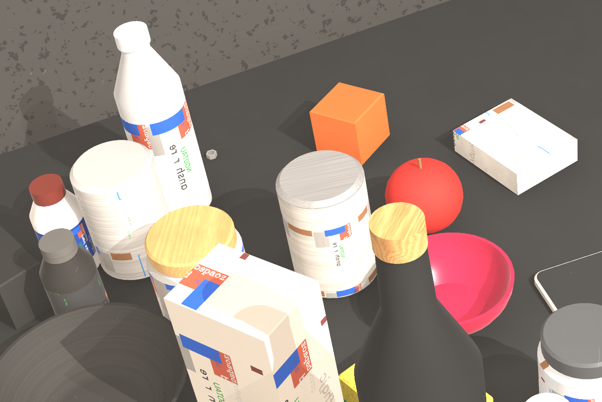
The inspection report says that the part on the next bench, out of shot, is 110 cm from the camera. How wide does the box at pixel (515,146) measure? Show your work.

Distance from the camera ≈ 111.2 cm
Opposite edges: (476, 117), (555, 173)
Size in pixels = √((555 − 476)² + (173 − 117)²) = 97 px
Focal length ≈ 1180 px
Physical size = distance from the camera × size in pixels / focal length = 111.2 × 97 / 1180 = 9.1 cm
